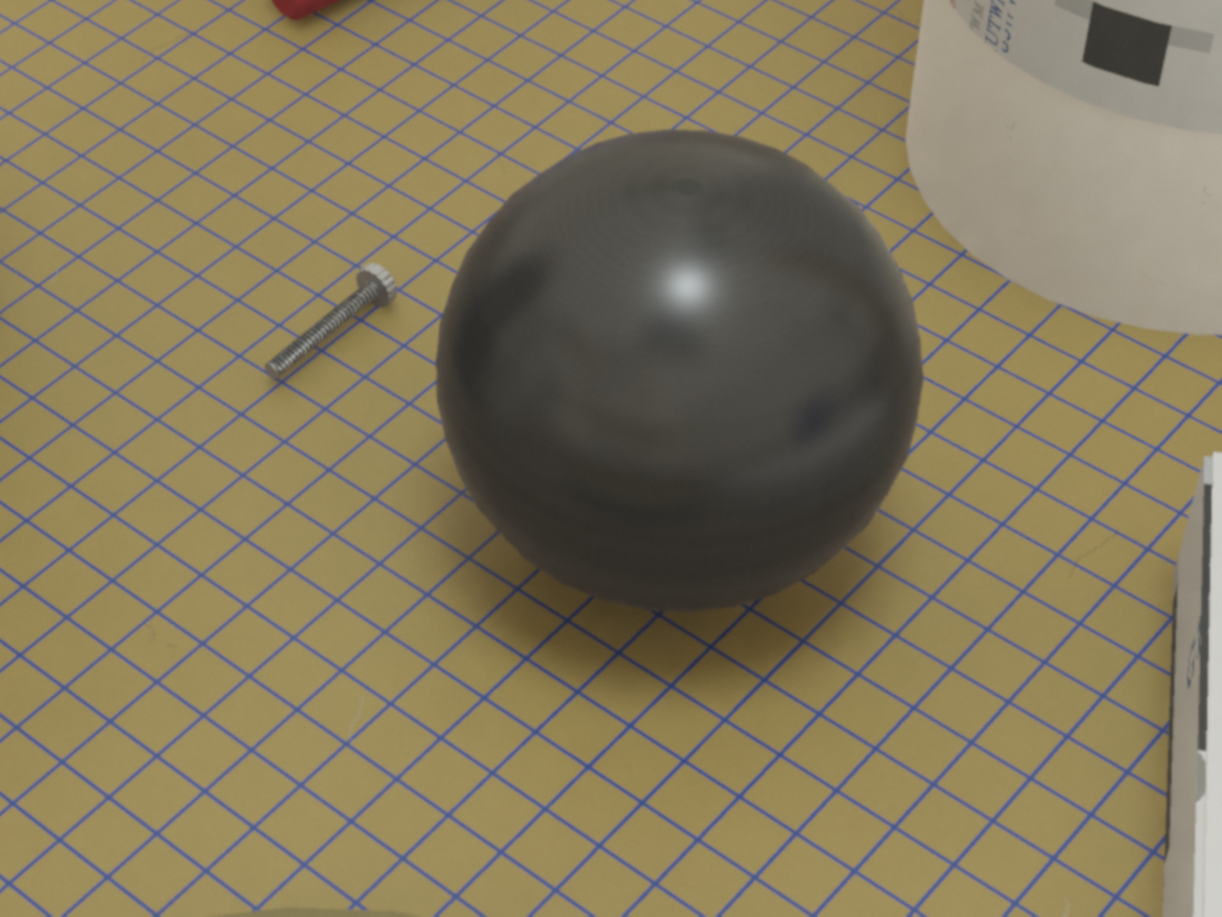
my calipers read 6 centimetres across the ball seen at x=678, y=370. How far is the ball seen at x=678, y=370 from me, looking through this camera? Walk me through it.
Physical size = 6.0 cm, as given
Endpoints: (436, 370), (922, 370)
Size in the image = 922 − 436 = 486 px
Focal length ≈ 2700 px
Depth = focal length × physical size ÷ size in the image = 2700 × 6.0 ÷ 486 = 33.3 cm
